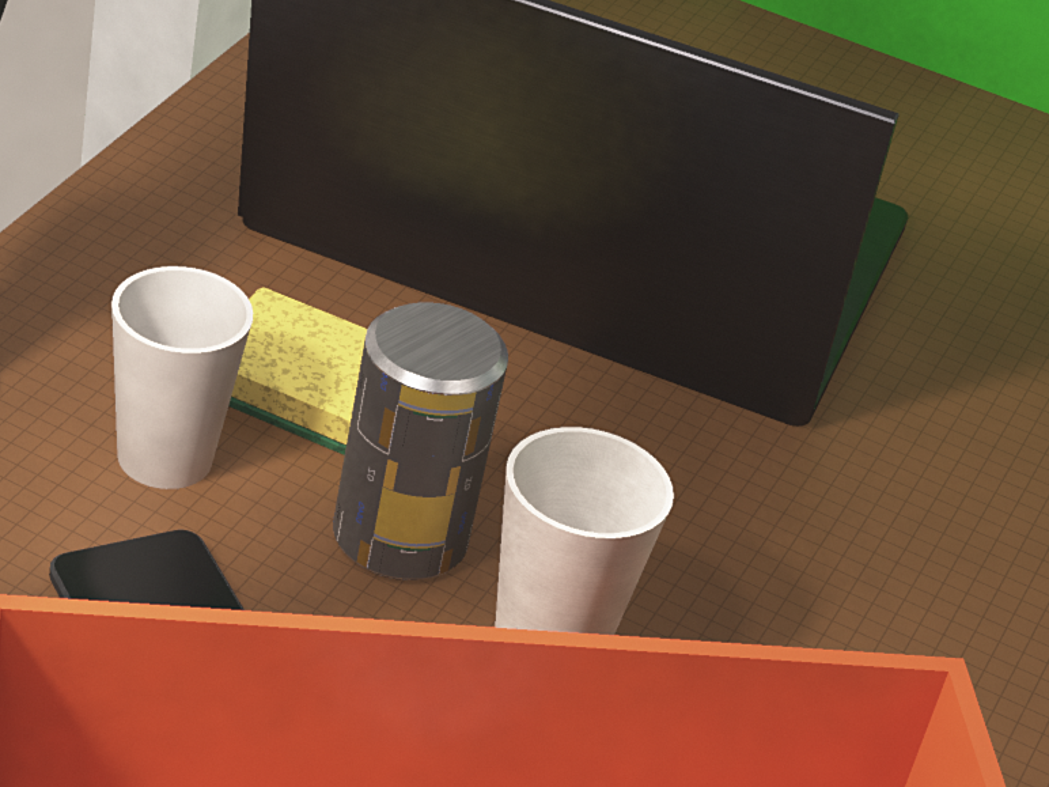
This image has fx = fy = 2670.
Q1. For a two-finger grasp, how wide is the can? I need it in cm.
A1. Just about 6.4 cm.

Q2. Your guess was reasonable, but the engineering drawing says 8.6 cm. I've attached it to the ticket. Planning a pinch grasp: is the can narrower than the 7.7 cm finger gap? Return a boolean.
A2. false

